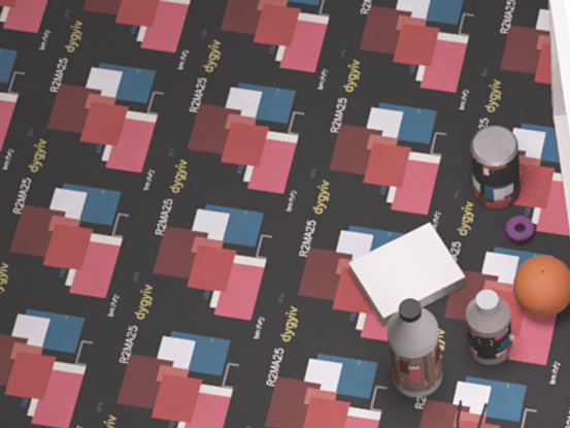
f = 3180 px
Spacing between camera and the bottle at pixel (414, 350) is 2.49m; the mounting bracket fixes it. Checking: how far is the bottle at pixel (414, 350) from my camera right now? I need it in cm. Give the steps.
Distance ~ 249.0 cm (as stated)
Answer: 249.0 cm
